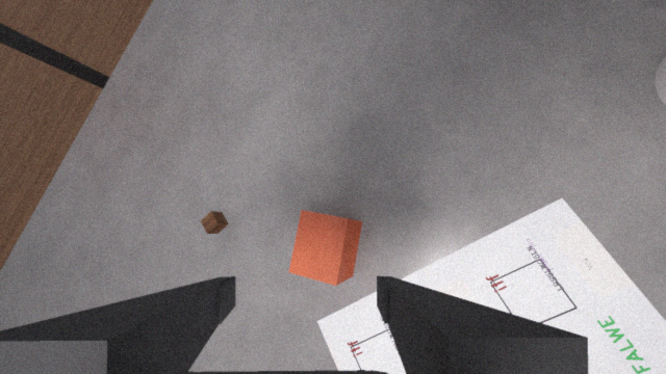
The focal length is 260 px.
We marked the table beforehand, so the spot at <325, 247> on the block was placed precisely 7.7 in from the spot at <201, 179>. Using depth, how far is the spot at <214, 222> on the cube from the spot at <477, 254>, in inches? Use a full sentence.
As the crow flies, the spot at <214, 222> on the cube to the spot at <477, 254> is 9.6 in.
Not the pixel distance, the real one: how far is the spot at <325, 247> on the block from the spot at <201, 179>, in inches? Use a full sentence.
The distance from the spot at <325, 247> on the block to the spot at <201, 179> is 7.7 in.
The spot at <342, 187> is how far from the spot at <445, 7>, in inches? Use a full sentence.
A string stretched from the spot at <445, 7> to the spot at <342, 187> would measure 7.6 in.
